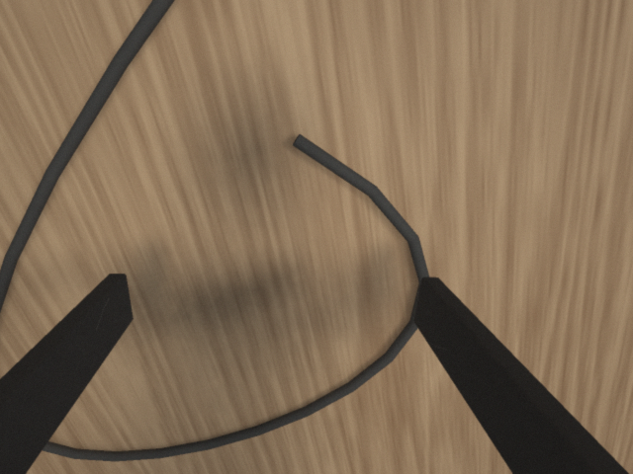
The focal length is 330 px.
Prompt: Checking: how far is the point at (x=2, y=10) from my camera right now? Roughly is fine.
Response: 11 centimetres.

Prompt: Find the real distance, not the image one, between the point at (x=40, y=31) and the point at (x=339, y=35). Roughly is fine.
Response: 11 centimetres.

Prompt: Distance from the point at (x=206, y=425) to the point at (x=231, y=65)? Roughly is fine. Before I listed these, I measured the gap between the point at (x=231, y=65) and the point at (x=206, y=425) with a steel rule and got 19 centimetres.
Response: 19 centimetres.

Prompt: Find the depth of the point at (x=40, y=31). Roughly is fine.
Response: 11 centimetres.

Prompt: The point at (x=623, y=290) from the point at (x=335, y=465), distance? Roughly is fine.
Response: 18 centimetres.

